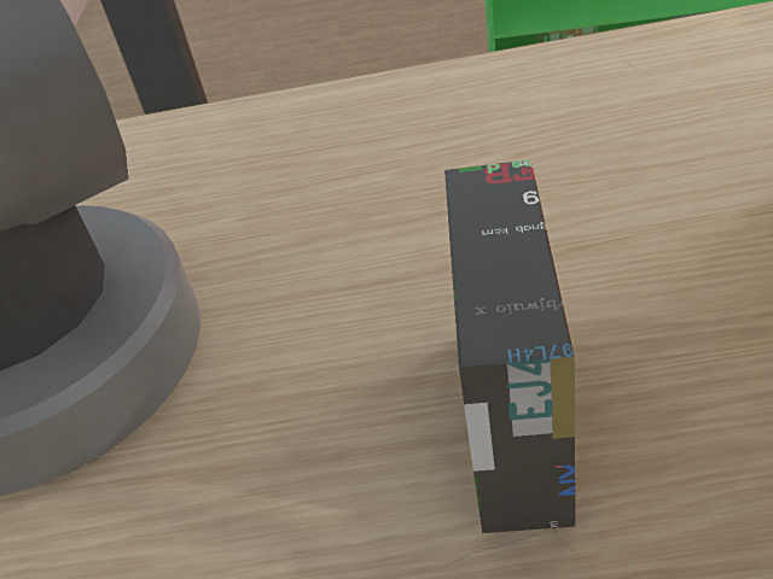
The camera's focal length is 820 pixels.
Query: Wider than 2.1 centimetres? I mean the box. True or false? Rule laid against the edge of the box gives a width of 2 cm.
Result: False
